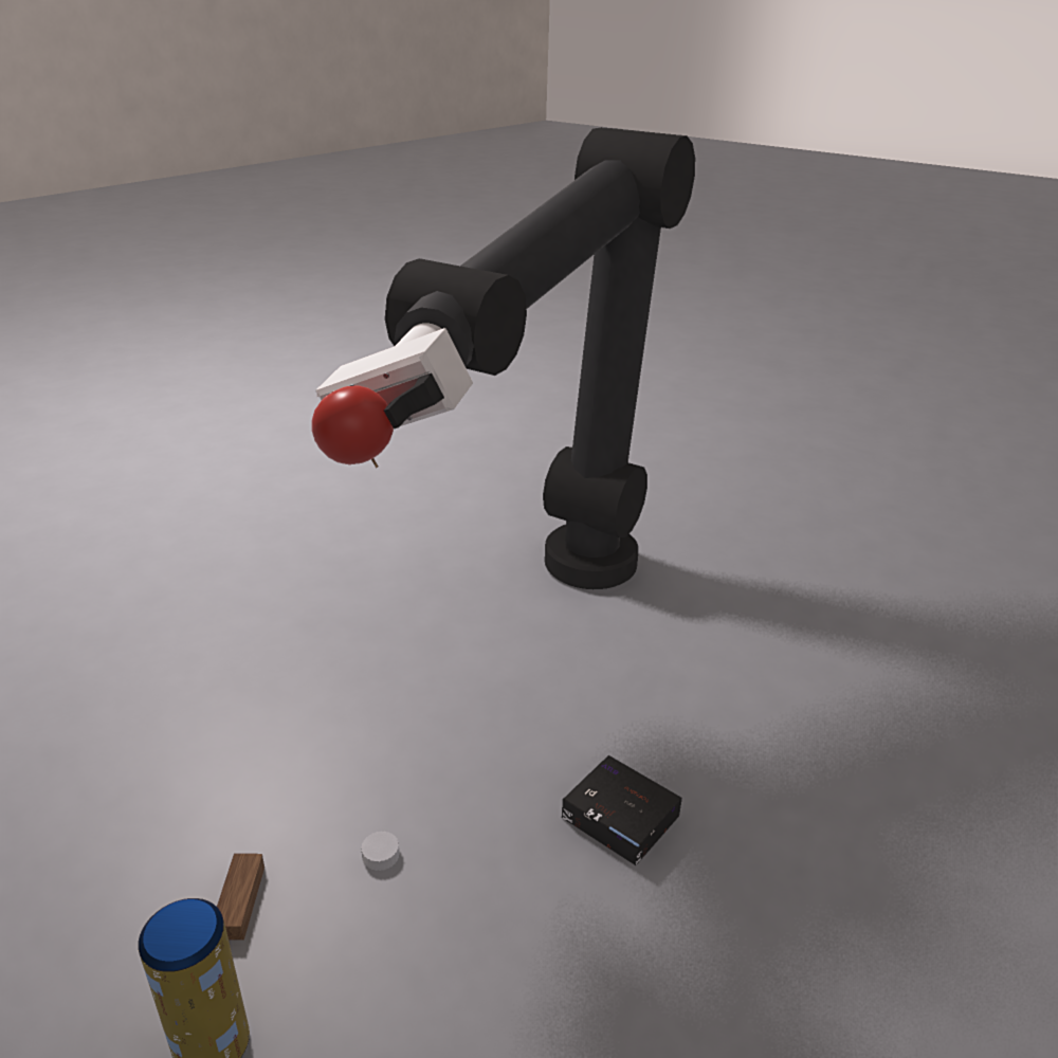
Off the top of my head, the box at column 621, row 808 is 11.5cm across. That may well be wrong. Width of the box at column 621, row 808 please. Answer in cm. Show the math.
Distance from the camera ≈ 82.7 cm
Endpoints: (581, 781), (663, 834)
Size in the image = √((663 - 581)² + (834 - 781)²) = 98 px
Focal length ≈ 900 px
Physical size = distance from the camera · size in the image / focal length = 82.7 · 98 / 900 = 9.0 cm
